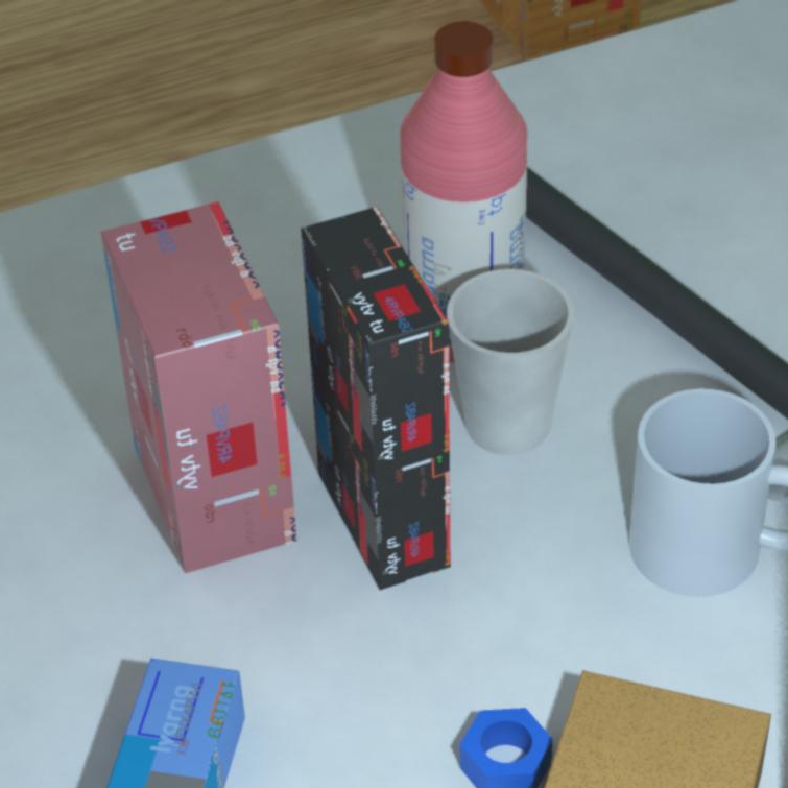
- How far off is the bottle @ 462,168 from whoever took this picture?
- about 1178 millimeters
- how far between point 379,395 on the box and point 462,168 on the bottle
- about 171 millimeters
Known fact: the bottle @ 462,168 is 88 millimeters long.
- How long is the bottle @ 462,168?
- 88 millimeters
